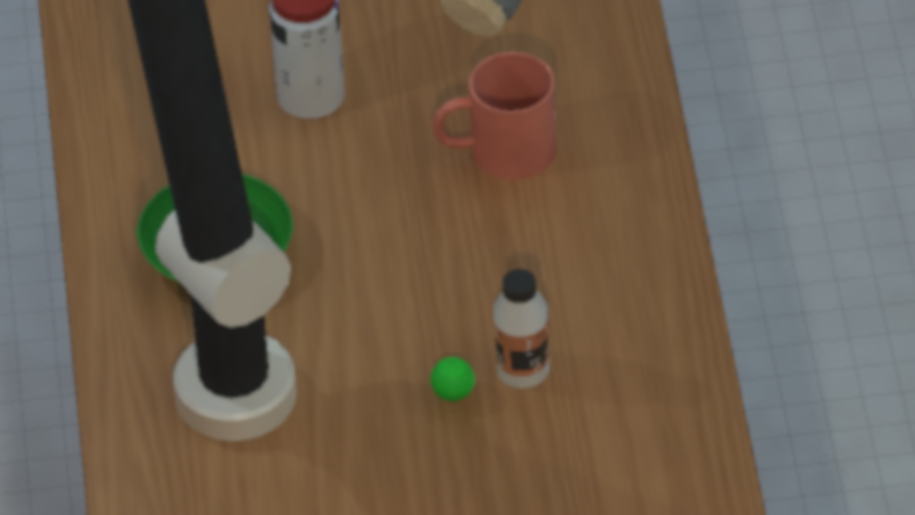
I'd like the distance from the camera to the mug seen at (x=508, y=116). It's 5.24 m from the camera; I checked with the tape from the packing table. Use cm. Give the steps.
Depth ≈ 524.0 cm (given)
So the depth is 524.0 cm.
